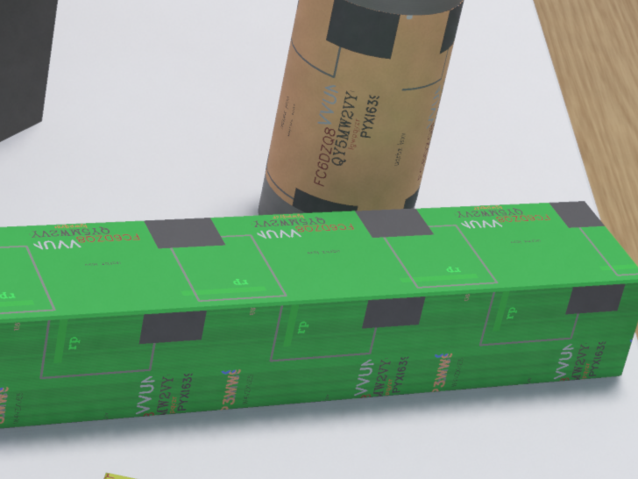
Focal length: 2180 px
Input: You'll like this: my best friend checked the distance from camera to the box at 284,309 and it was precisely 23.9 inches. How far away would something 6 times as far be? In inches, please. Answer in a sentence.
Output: It works out to 143.4 inches.
